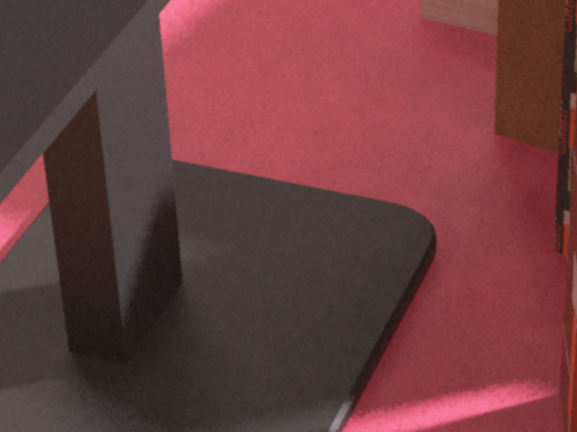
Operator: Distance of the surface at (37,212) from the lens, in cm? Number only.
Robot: 91
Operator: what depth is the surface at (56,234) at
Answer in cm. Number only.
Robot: 78
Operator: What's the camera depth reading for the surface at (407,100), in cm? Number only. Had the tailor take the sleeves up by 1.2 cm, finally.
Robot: 97
